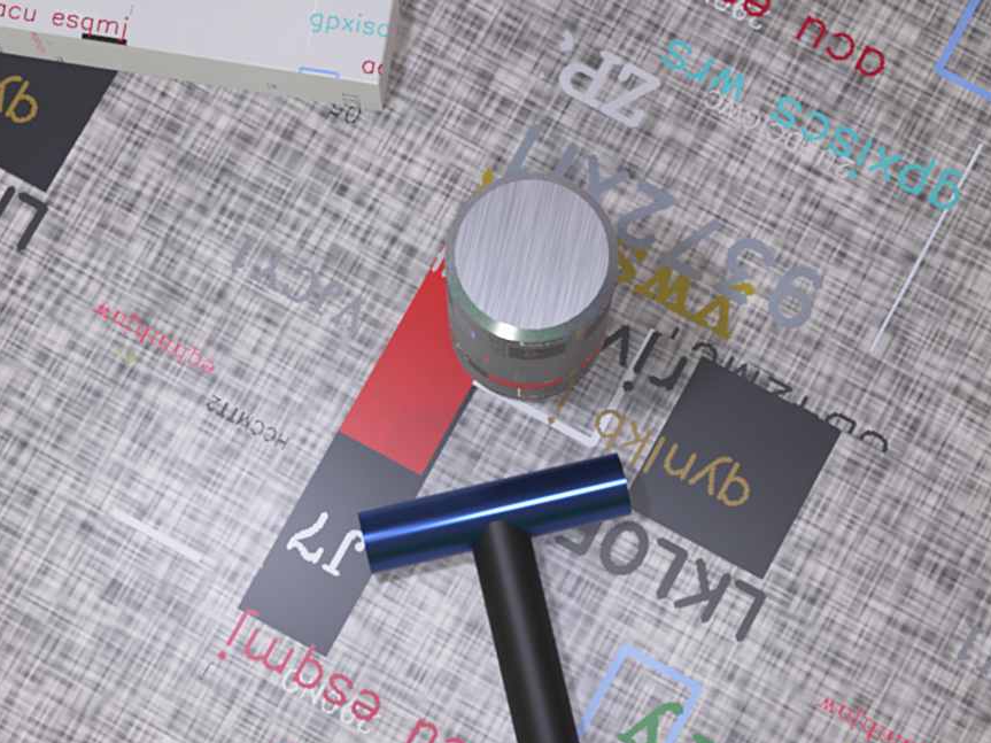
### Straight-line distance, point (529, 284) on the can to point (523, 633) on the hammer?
About 15.5cm

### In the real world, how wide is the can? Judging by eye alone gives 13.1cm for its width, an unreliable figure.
About 6.3cm

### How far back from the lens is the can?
About 95cm

